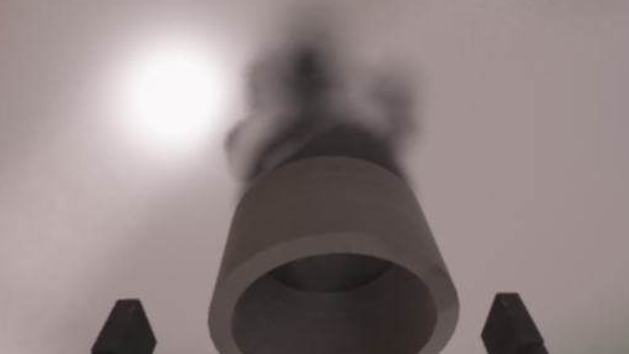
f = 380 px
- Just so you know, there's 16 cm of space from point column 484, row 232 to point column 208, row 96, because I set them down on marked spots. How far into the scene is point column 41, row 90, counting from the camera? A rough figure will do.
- 16 cm
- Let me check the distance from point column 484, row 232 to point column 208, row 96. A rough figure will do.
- 16 cm
